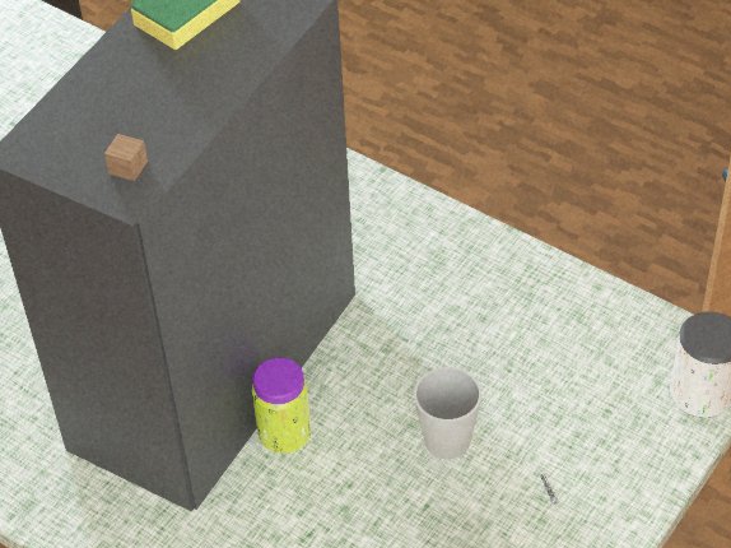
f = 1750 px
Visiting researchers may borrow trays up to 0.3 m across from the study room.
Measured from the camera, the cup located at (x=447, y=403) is 2 m away.
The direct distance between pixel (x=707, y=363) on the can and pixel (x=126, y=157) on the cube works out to 0.7 m.
